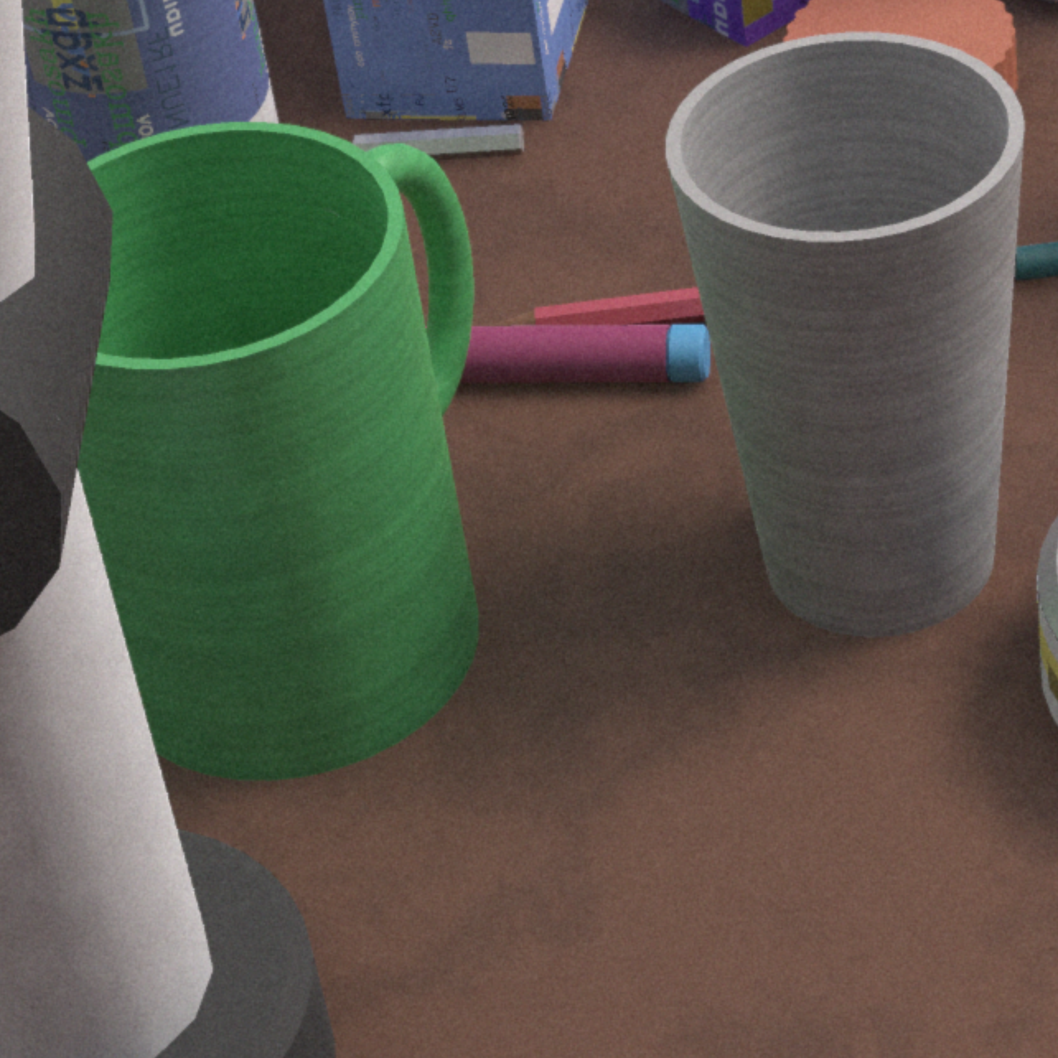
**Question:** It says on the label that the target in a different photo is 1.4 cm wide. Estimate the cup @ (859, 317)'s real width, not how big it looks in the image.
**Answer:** It measures about 6.1 cm.

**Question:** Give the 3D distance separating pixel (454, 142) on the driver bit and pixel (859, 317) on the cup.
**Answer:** I get 24 cm.

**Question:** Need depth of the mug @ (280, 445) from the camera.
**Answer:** Around 65.5 cm.

